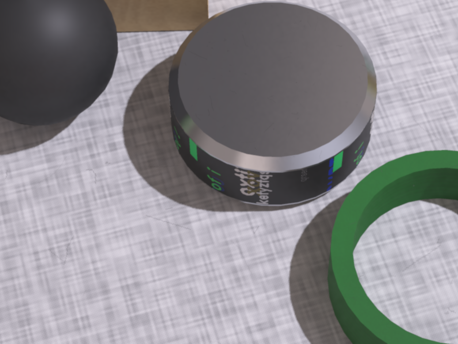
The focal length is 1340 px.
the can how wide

approx. 8.3 centimetres

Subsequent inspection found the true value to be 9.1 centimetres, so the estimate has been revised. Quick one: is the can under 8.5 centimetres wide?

no

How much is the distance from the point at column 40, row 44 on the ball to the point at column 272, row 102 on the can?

approx. 10.4 centimetres

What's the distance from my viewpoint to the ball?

approx. 57.6 centimetres

